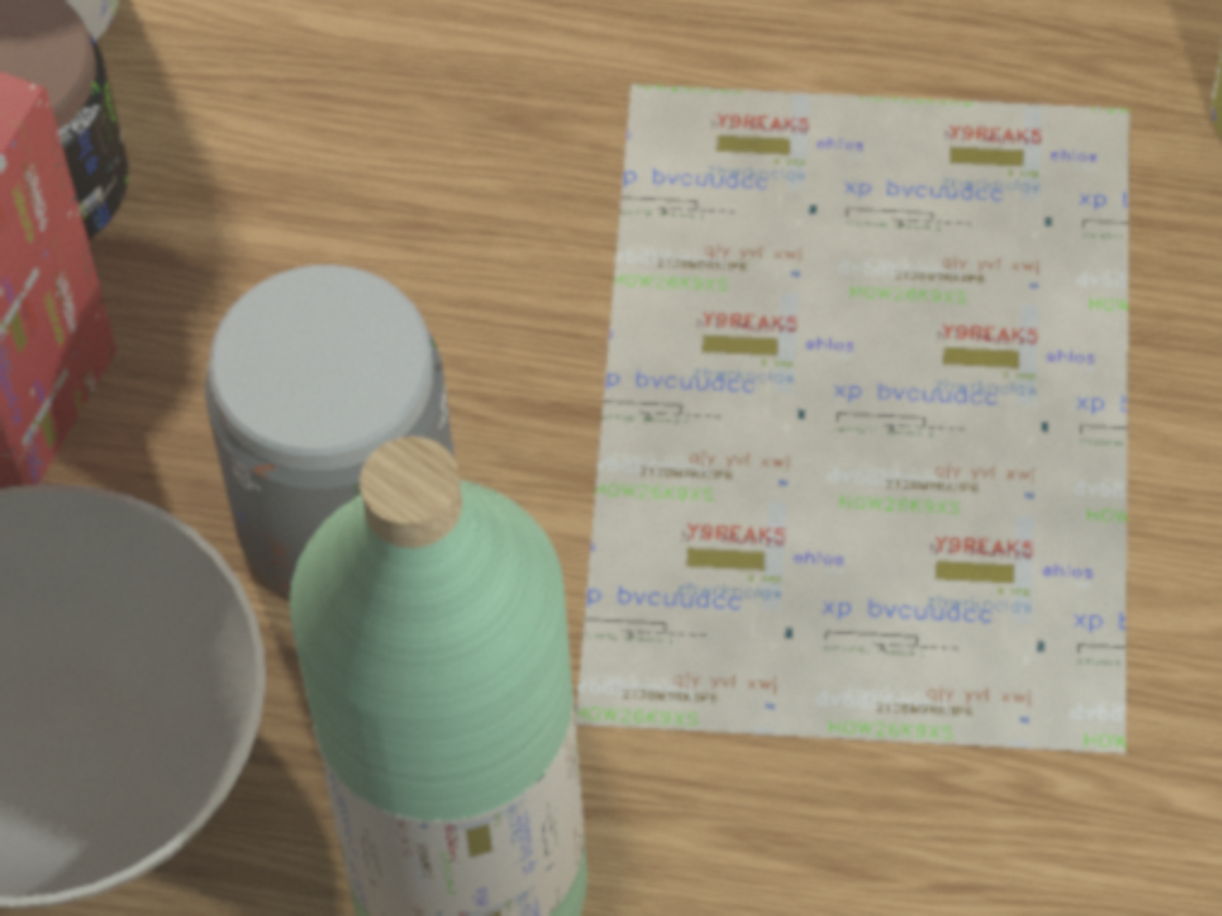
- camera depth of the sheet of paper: 1519 mm
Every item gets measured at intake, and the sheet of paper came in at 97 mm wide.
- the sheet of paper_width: 97 mm
